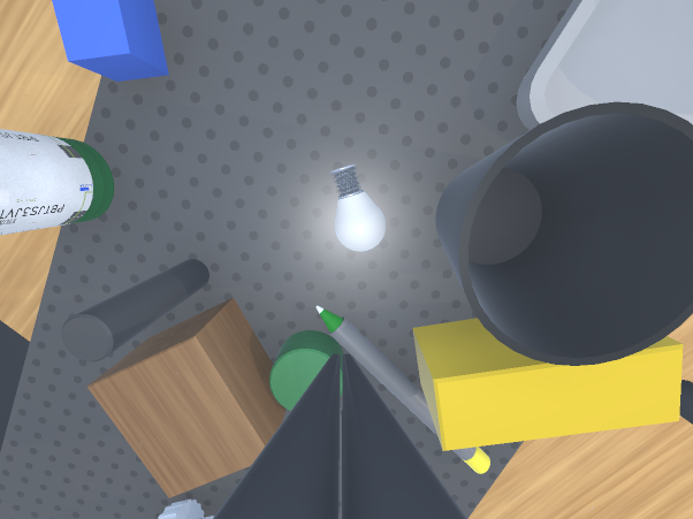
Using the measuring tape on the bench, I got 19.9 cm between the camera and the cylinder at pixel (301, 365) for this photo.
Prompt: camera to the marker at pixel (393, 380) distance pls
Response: That's 21.5 cm.

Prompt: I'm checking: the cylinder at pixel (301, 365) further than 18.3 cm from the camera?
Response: yes

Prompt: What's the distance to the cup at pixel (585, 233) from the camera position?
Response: 16.7 cm.

